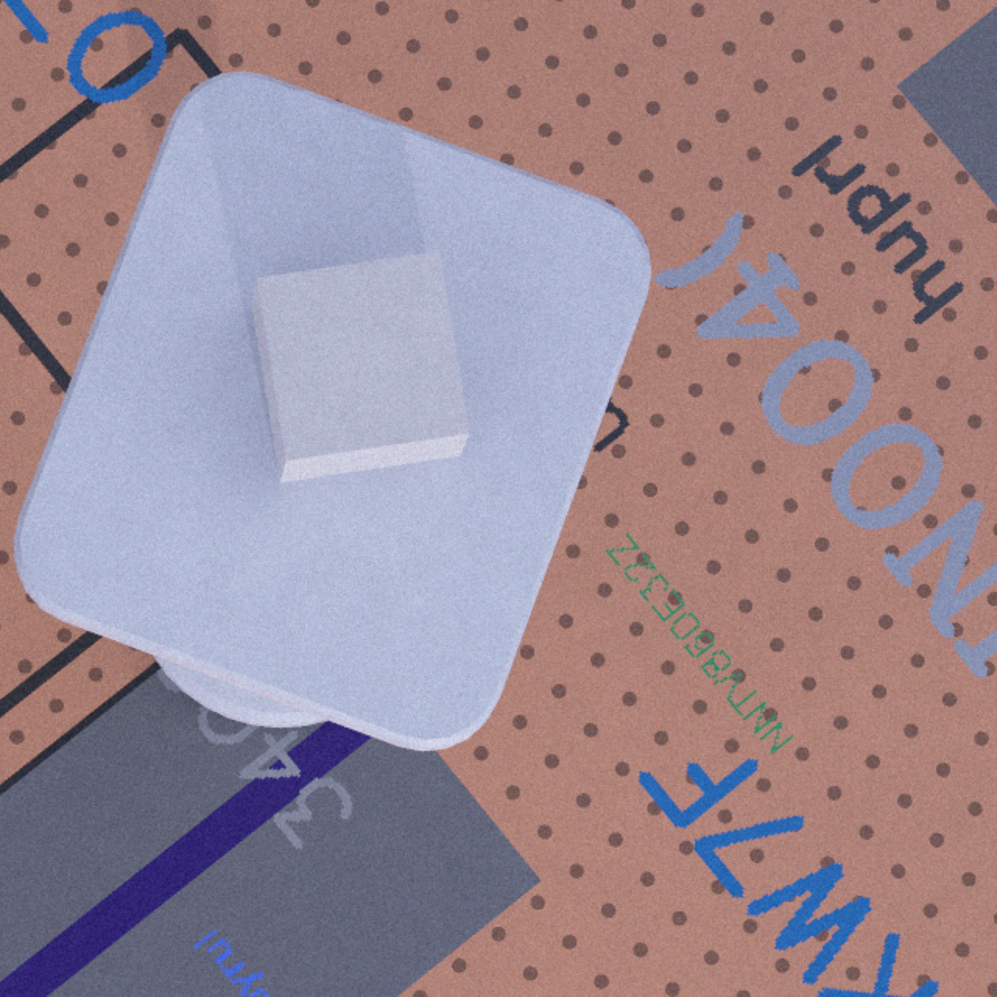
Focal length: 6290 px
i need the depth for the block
Roughly 97.1 cm.

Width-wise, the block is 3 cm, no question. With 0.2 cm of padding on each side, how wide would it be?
3.4 cm.

